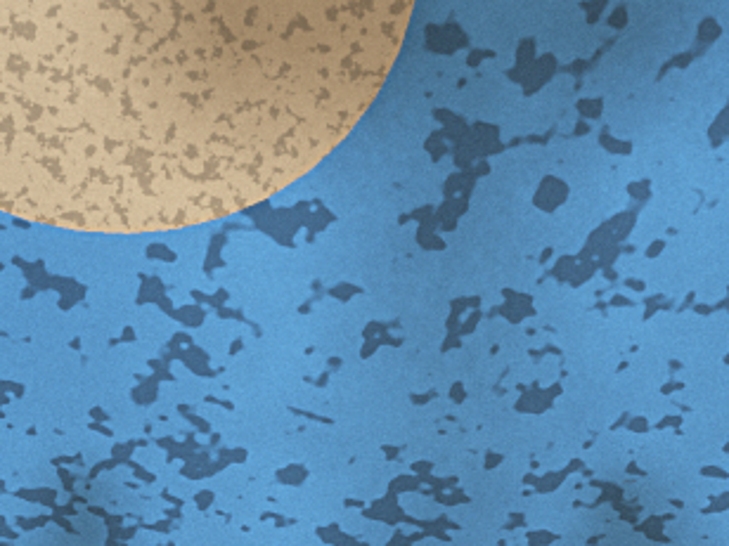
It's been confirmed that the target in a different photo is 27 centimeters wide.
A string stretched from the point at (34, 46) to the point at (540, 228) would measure 9 centimeters.
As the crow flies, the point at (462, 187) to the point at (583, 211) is 2 centimeters.
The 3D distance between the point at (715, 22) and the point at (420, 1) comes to 4 centimeters.
